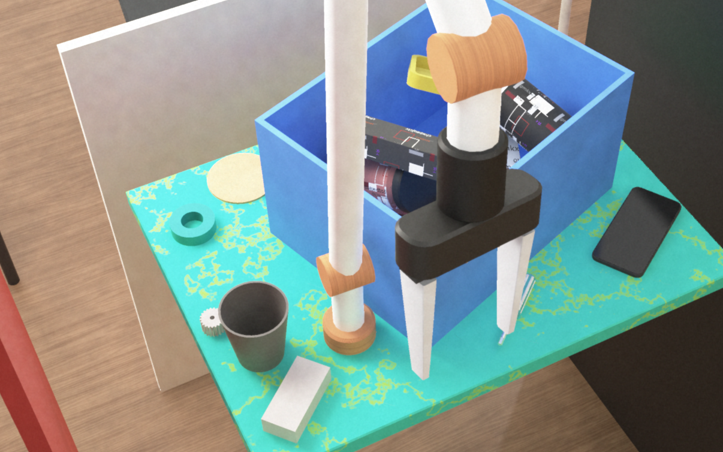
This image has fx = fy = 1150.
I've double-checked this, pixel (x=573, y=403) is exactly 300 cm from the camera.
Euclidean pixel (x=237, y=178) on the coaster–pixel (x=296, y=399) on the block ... 51.3 cm
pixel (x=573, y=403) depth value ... 300 cm
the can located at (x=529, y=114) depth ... 190.5 cm
